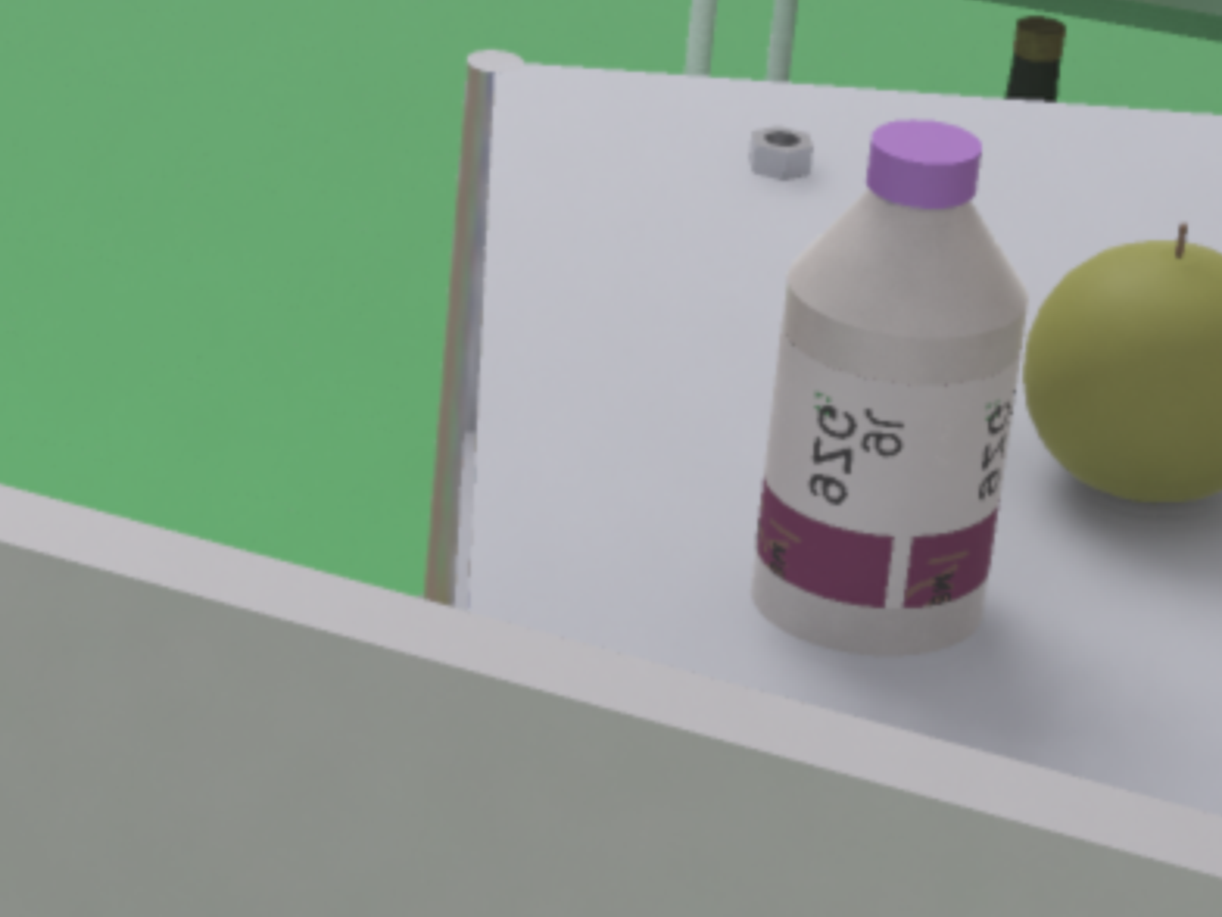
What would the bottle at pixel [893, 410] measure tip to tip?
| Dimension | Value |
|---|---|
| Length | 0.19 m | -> 0.19 m
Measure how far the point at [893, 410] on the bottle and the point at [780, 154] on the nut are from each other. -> 0.43 m
